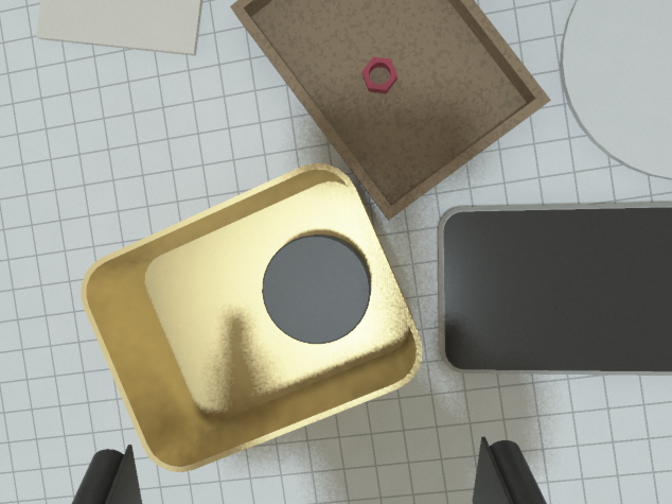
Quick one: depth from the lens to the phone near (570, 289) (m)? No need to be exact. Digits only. 0.23
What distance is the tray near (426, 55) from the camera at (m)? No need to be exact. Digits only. 0.23
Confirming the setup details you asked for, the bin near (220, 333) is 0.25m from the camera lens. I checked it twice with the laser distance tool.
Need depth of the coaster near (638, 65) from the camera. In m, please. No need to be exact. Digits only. 0.23
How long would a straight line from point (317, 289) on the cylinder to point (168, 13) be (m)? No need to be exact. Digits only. 0.14
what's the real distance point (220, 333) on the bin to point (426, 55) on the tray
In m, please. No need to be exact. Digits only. 0.15
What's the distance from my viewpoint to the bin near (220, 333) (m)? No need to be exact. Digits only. 0.25
